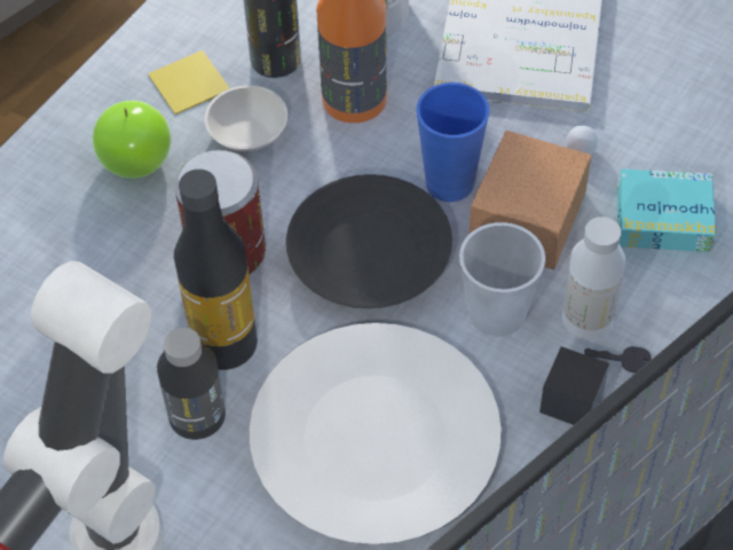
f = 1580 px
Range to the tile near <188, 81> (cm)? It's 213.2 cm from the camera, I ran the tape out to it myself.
213.2 cm
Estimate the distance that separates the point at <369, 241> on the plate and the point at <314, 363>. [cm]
Roughly 19.7 cm
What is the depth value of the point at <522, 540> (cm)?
Roughly 117.6 cm
